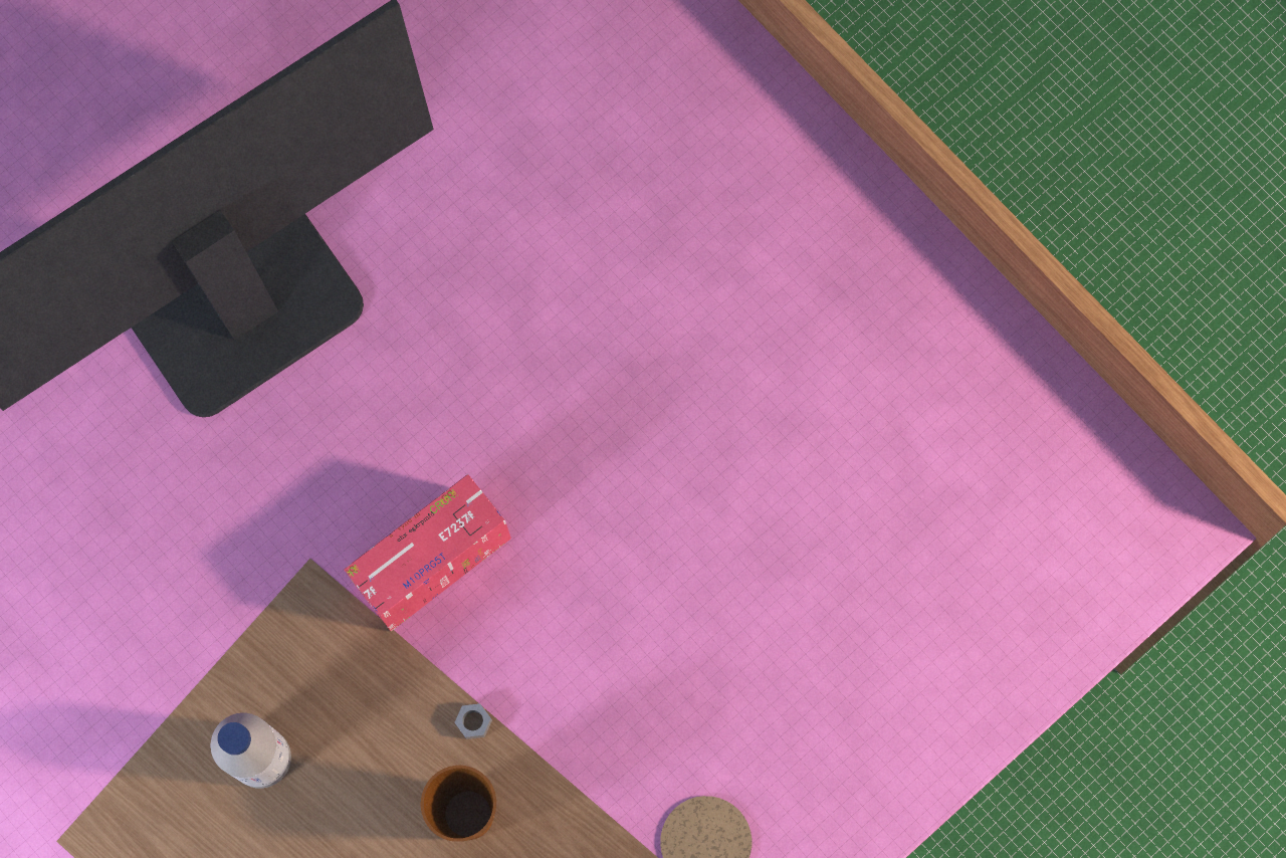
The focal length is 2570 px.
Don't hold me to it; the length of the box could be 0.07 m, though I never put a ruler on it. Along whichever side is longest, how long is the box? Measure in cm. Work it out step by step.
Depth ~ 255.8 cm
Edges: (367, 600), (491, 504)
Size in pixels = sqrt((491 - 367)**2 + (600 - 504)**2) = 157 px
Real size = depth * size in pixels / focal length = 255.8 * 157 / 2570 = 15.6 cm
